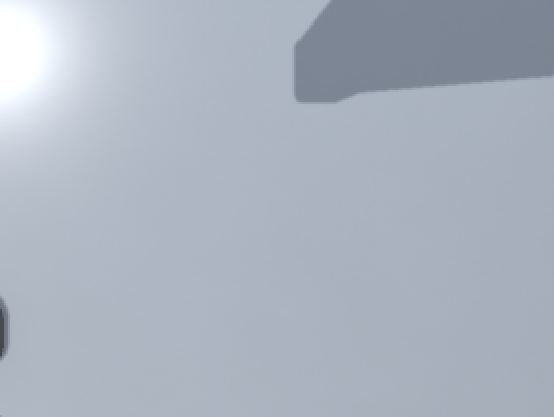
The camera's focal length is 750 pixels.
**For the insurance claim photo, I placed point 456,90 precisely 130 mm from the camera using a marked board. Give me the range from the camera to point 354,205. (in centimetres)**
14.2

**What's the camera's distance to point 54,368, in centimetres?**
16.6

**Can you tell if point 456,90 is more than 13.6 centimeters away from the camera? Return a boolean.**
False

